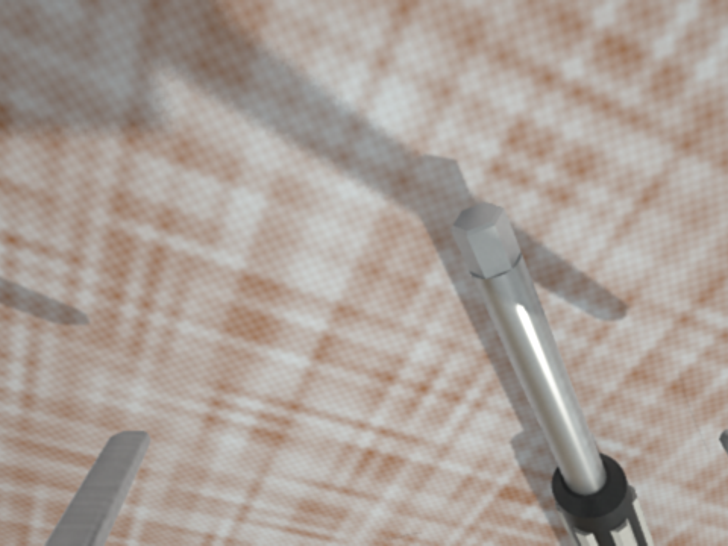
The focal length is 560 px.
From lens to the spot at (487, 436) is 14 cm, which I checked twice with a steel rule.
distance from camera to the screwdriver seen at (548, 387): 11 cm.
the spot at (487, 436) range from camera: 14 cm.
